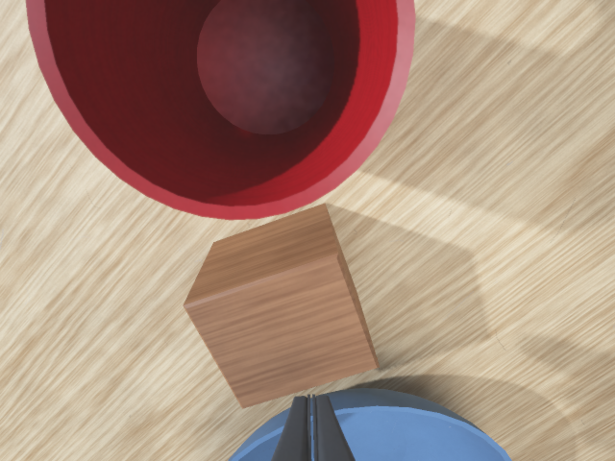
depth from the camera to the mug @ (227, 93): 6.6 inches
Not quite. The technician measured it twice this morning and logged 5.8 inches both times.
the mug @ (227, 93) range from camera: 5.8 inches
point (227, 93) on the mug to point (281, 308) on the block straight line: 3.4 inches
